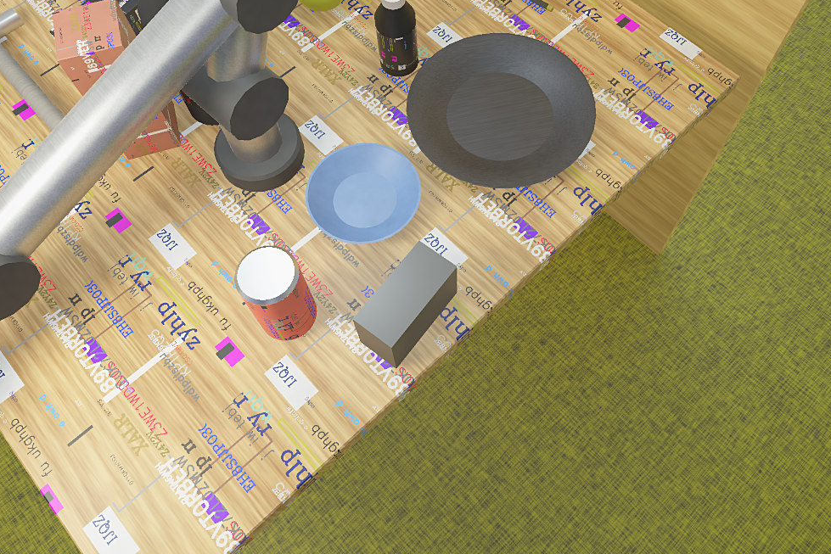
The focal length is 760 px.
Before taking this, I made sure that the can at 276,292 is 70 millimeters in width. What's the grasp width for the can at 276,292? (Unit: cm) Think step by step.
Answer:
Real span ≈ 7.0 cm (your figure)
Answer: 7.0 cm
